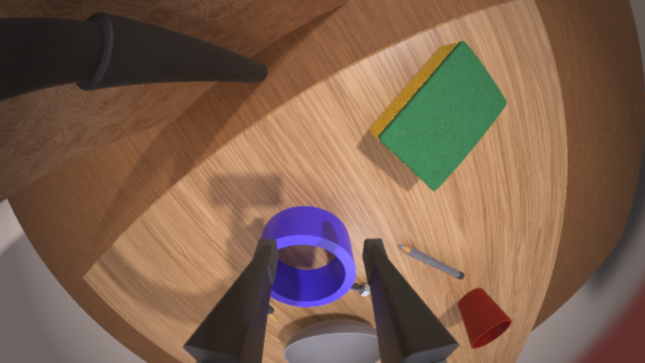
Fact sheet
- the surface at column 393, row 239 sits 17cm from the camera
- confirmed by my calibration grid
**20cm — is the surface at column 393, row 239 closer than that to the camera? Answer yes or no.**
yes

